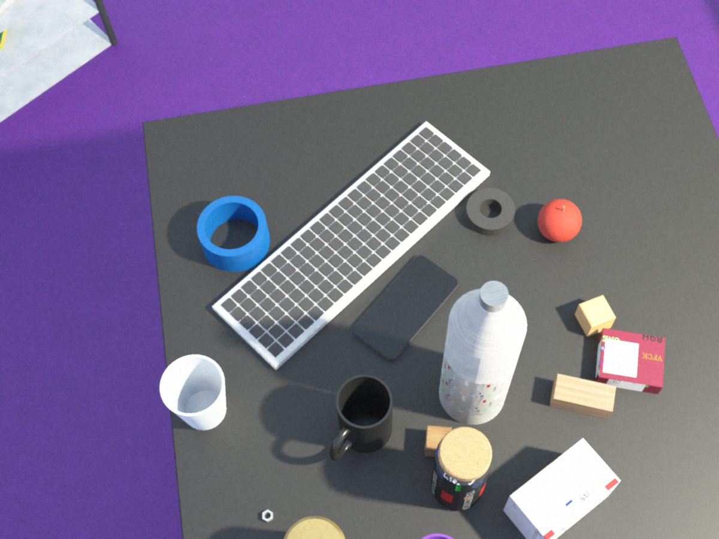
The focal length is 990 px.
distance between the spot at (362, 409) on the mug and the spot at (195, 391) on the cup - 225 mm
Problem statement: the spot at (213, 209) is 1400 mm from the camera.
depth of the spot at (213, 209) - 1400 mm
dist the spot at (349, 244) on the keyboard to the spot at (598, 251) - 354 mm
